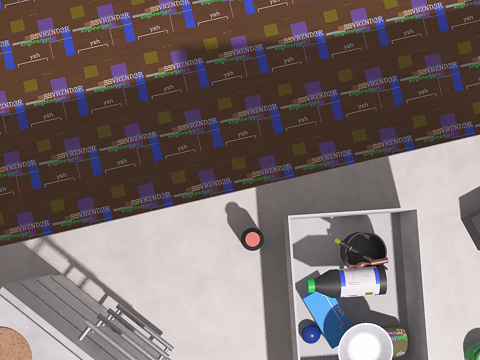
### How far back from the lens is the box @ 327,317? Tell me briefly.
Looks like 2.13 metres.

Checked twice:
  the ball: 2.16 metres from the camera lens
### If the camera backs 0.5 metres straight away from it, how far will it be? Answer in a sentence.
Going by the figure you gave, it's 2.66 metres.

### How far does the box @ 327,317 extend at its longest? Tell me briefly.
0.11 metres end to end.

